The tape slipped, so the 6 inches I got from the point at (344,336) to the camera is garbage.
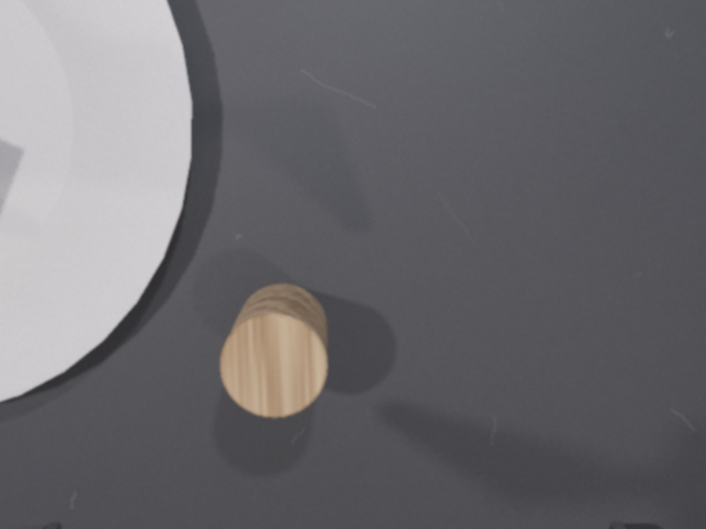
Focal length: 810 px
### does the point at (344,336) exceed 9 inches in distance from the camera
yep

